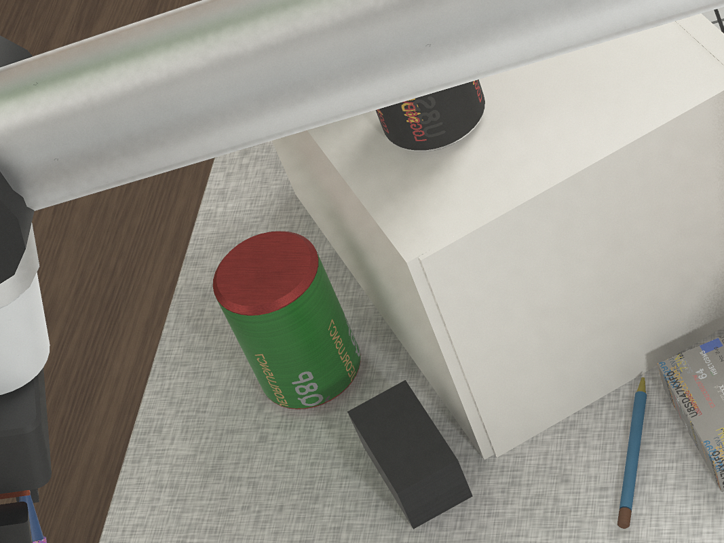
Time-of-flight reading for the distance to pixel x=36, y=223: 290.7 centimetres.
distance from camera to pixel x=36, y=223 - 290.7 centimetres
